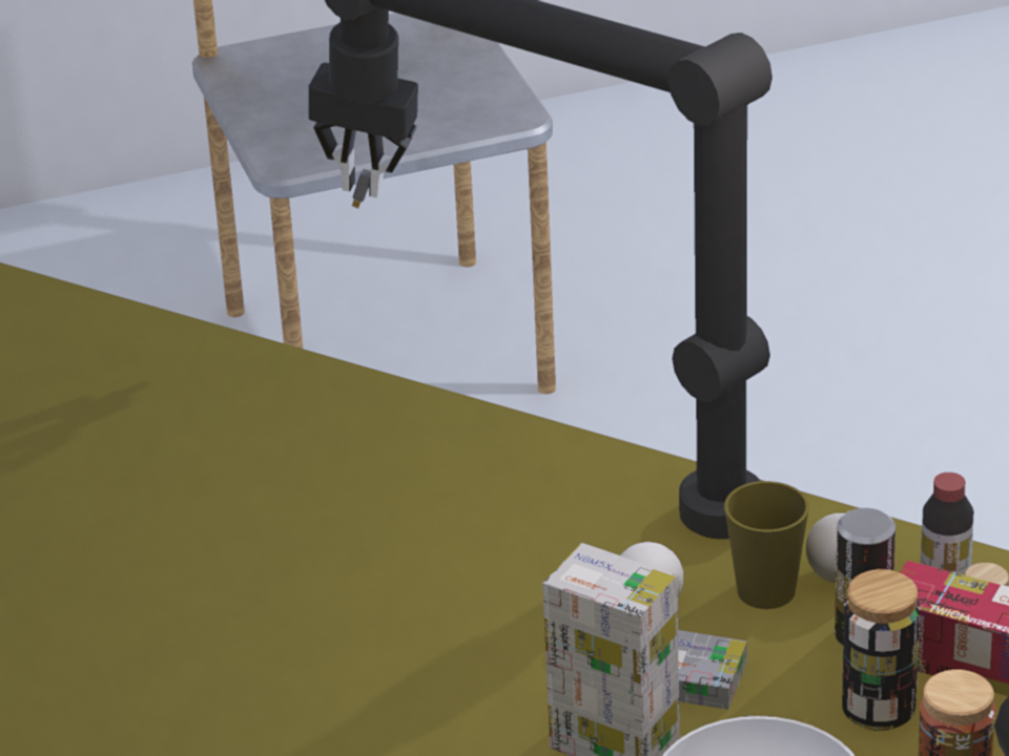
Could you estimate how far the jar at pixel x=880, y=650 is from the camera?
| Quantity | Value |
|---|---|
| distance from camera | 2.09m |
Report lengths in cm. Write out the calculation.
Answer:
Depth ≈ 209.0 cm, as given
There's nothing to calculate: the depth is 209.0 cm.
